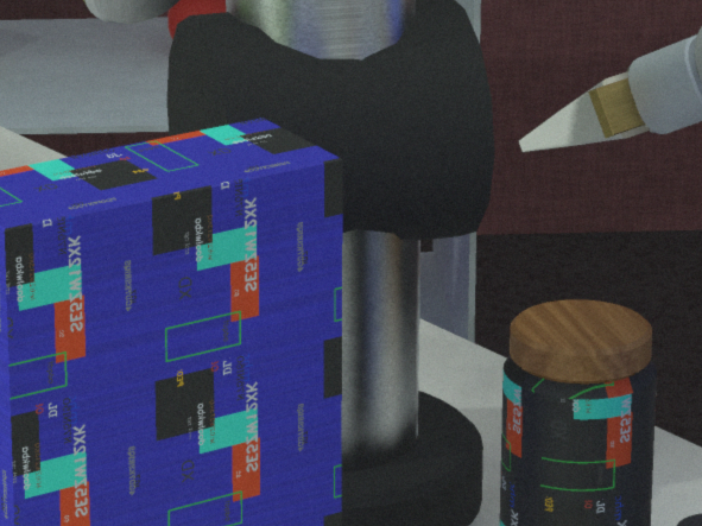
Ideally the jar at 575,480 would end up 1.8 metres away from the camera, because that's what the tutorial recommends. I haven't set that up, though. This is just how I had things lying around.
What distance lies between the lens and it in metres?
1.4 metres from the camera.
